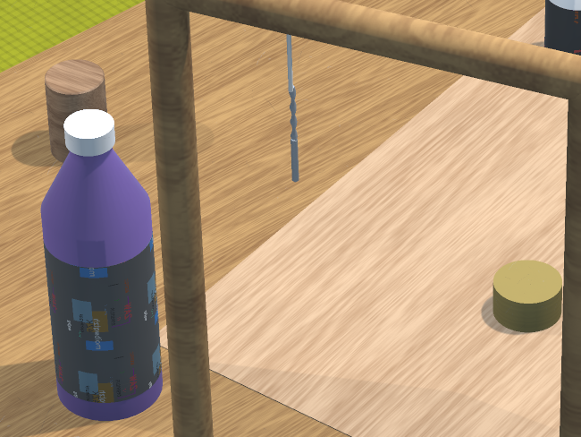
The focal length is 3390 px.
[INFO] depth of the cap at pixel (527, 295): 2.17 m
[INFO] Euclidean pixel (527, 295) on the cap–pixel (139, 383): 0.26 m
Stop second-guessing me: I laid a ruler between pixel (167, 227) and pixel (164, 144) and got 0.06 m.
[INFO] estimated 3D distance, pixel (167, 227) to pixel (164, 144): 0.06 m
